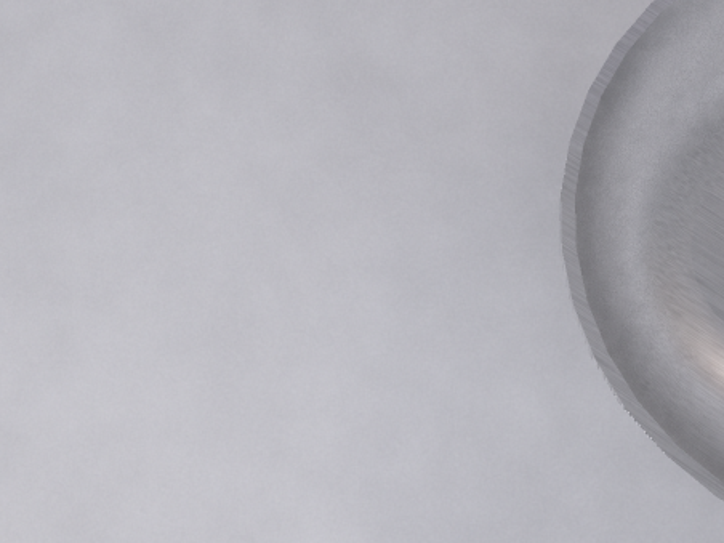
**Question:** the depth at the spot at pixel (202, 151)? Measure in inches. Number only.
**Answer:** 9.4

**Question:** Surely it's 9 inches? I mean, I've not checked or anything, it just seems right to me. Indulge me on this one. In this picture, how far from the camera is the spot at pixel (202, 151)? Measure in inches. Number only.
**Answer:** 9.4

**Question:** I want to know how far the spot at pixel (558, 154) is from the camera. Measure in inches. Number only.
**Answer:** 9.2

